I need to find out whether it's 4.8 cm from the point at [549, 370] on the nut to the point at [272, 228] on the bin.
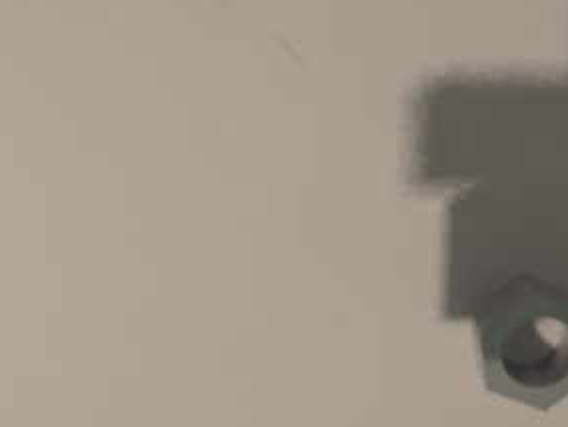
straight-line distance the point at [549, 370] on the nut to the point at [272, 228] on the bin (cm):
4.6
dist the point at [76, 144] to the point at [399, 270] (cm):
5
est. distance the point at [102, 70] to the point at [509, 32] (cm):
5.6
